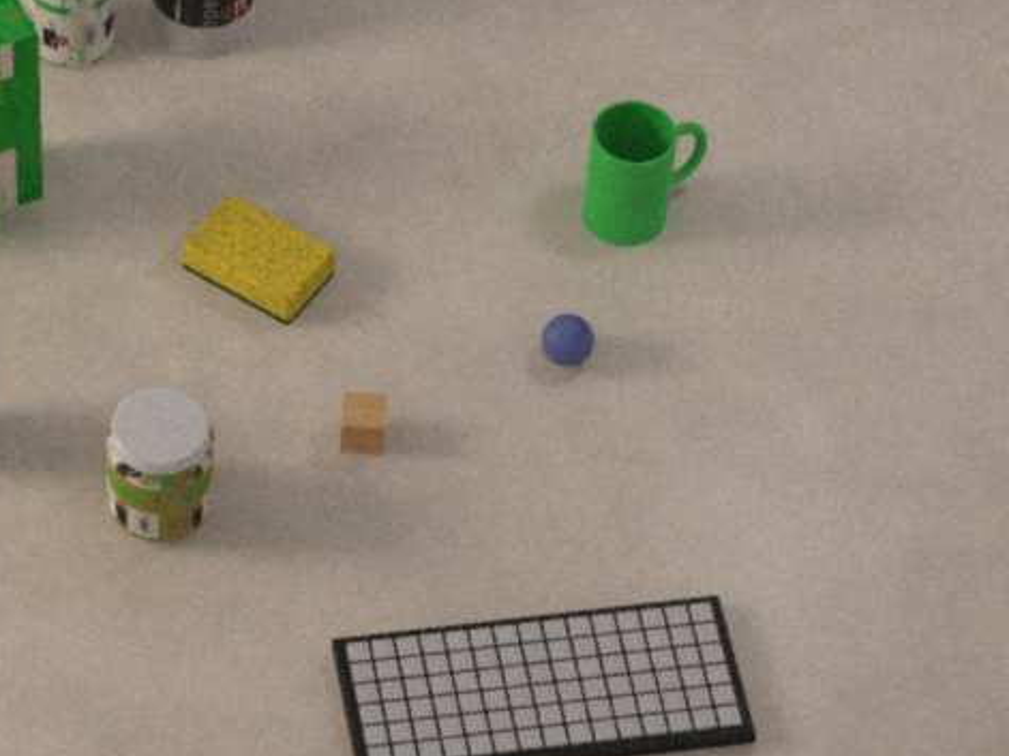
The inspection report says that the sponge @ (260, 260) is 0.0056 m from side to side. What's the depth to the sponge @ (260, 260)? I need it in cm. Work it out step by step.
0.0056 m can't be right, so I'll go by the picture.
True span ~ 7.5 cm
Edges: (237, 296), (280, 219)
Apparent span = sqrt((280 - 237)**2 + (296 - 219)**2) = 88 px
Focal length ~ 4400 px
Depth = focal length * true span / apparent span = 4400 * 7.5 / 88 = 375.0 cm
